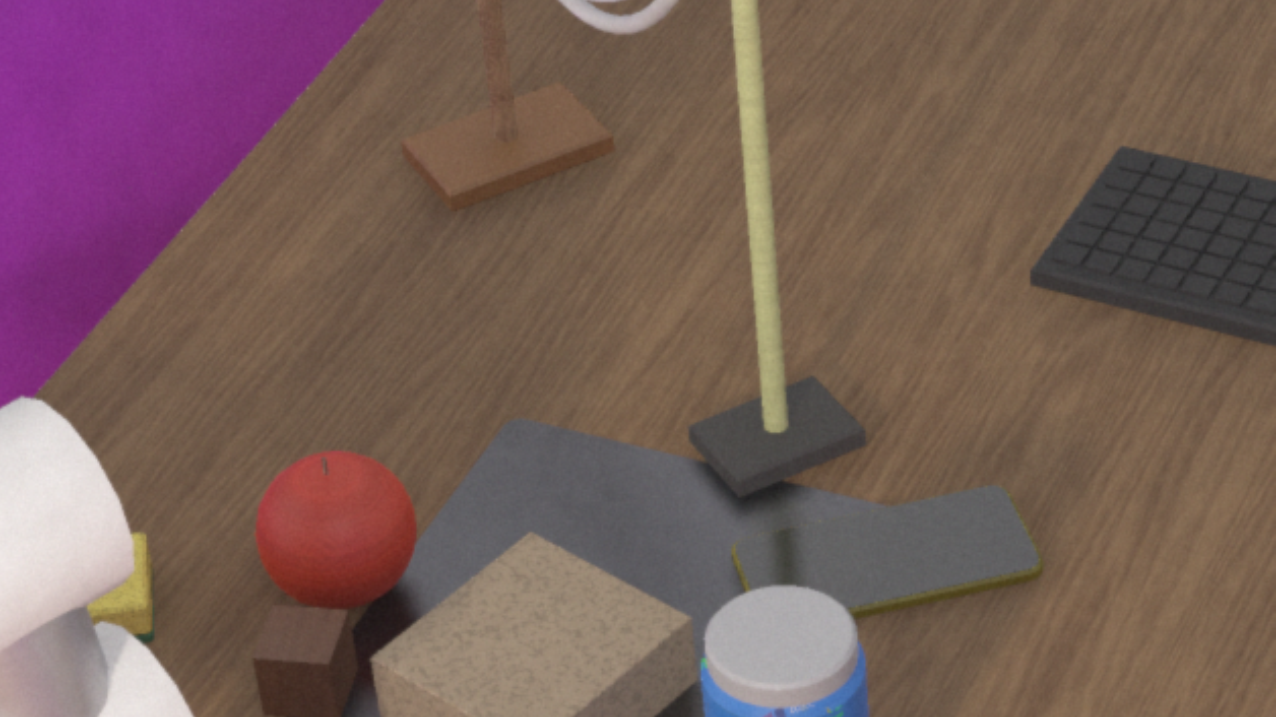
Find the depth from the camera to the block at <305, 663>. I'd say 1.84 meters.
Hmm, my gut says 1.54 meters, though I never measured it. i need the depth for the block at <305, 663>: 1.84 meters, roughly.
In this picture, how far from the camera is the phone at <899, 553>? The phone at <899, 553> sits about 1.9 meters away.
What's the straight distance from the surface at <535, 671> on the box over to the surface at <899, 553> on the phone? 0.22 meters or so.
